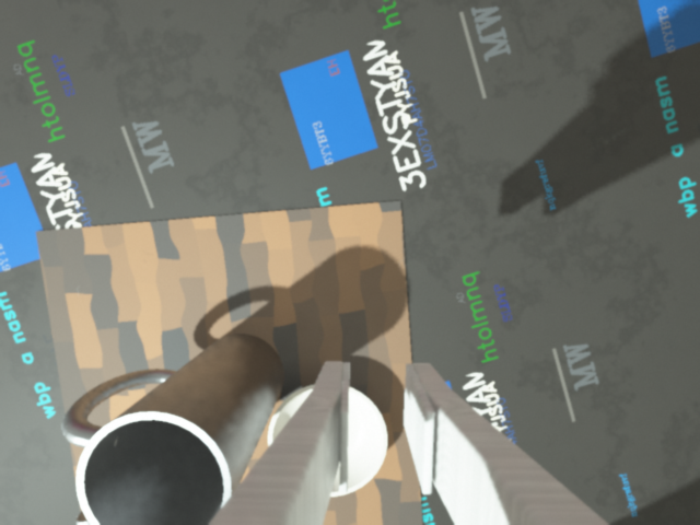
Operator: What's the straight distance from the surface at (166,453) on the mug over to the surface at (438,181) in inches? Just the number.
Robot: 10
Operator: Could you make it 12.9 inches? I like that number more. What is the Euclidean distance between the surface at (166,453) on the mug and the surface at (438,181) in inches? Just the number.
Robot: 10
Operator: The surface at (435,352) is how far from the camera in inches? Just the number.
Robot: 9.7
